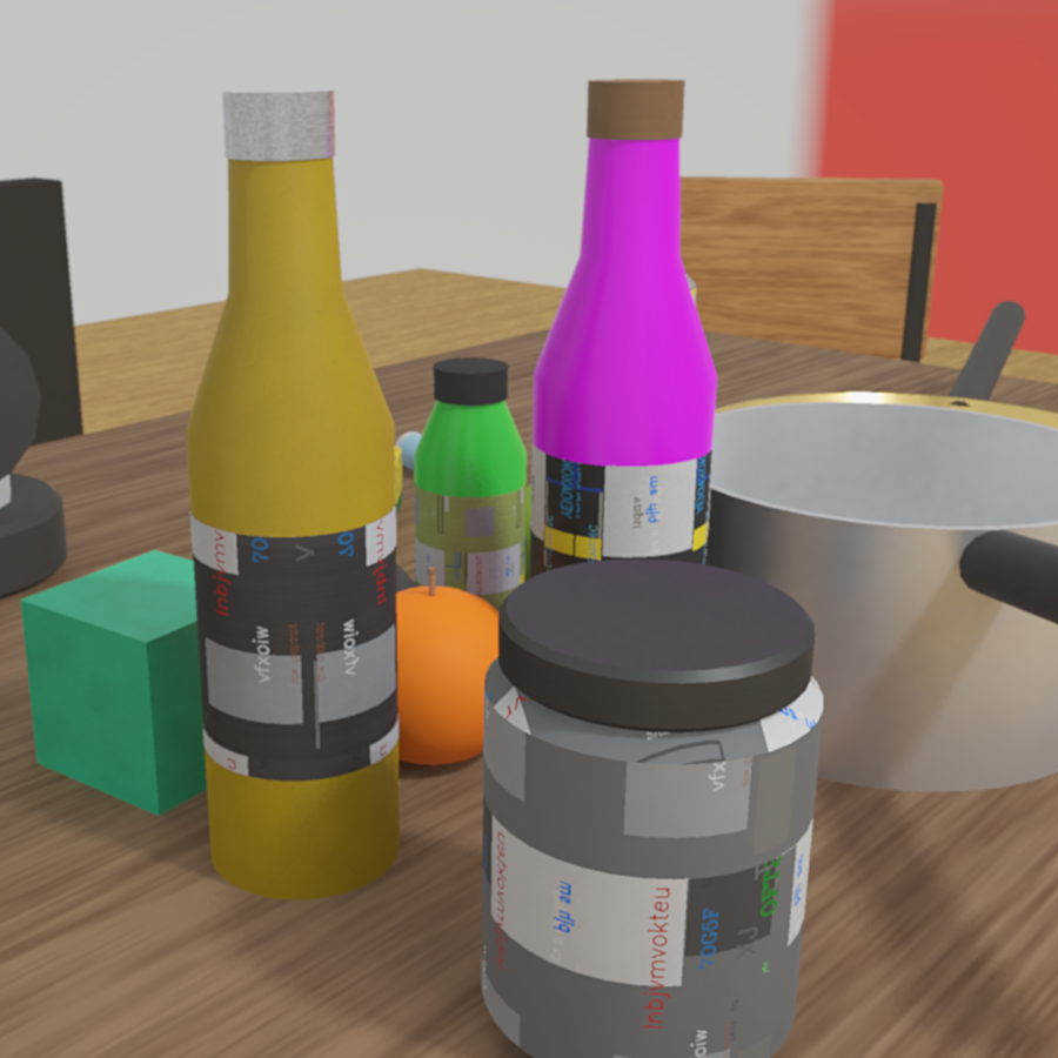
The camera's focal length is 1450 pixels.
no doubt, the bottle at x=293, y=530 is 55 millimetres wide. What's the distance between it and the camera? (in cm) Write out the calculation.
True span = 5.5 cm (given)
Opposite edges: (189, 495), (394, 492)
Span in pixels = √((394 - 189)² + (495 - 492)²) = 205 px
Distance from the camera = focal length · true span / span in pixels = 1450 · 5.5 / 205 = 38.9 cm
